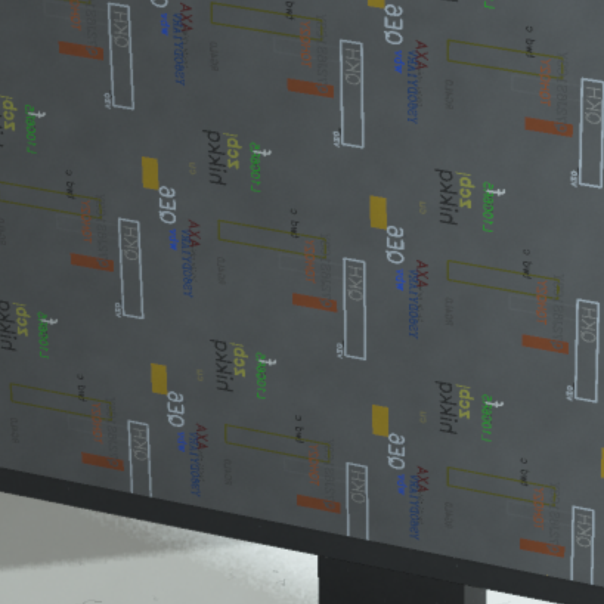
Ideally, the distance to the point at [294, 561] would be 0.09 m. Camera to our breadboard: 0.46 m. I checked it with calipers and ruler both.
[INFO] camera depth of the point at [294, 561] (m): 1.64
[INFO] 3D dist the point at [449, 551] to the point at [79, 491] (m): 0.14
